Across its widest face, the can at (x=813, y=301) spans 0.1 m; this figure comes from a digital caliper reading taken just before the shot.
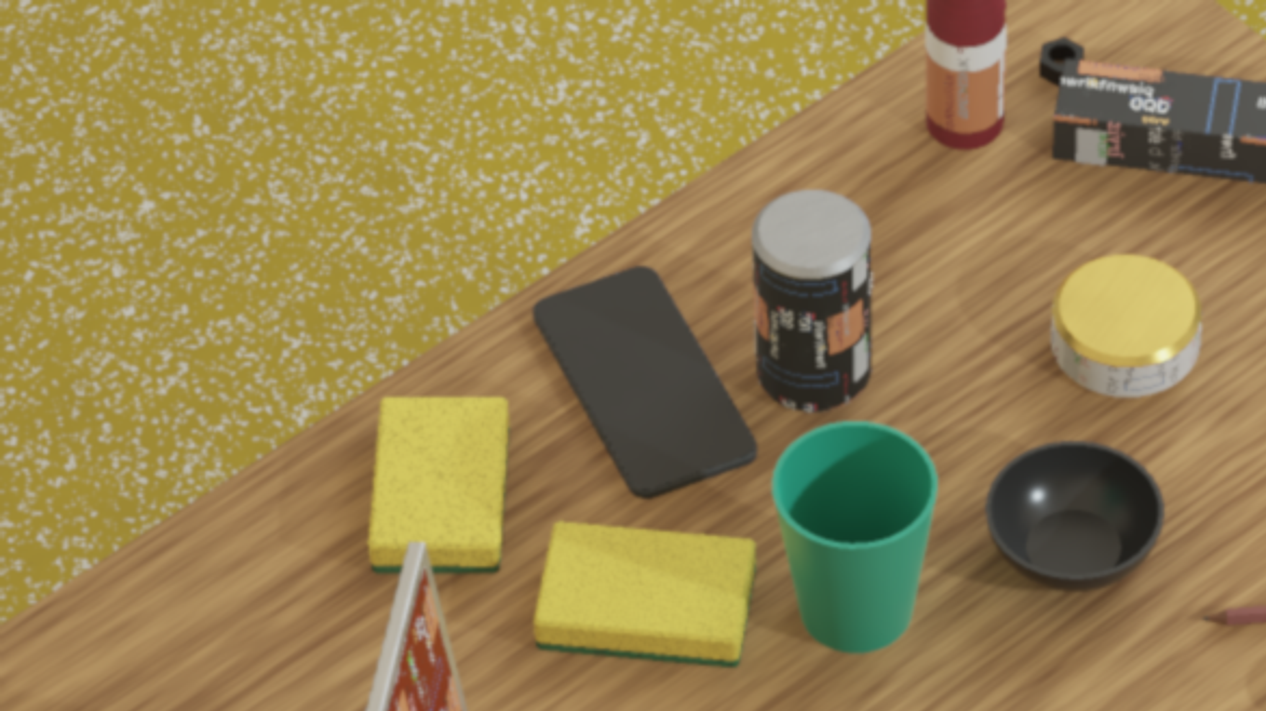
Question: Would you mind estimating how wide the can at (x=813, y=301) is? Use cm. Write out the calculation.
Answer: True size = 10.0 cm (your figure)
Answer: 10.0 cm
